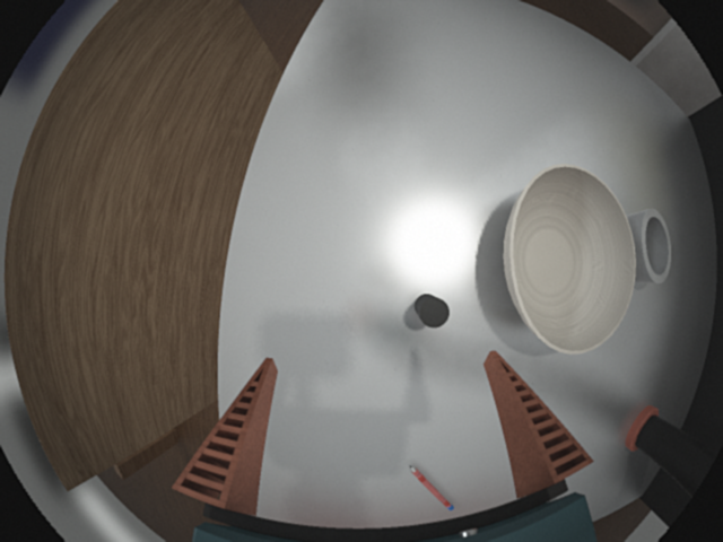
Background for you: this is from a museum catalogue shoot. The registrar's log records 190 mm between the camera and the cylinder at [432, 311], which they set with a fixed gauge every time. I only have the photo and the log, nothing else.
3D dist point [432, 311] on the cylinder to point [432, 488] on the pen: 248 mm.
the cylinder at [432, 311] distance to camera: 190 mm.
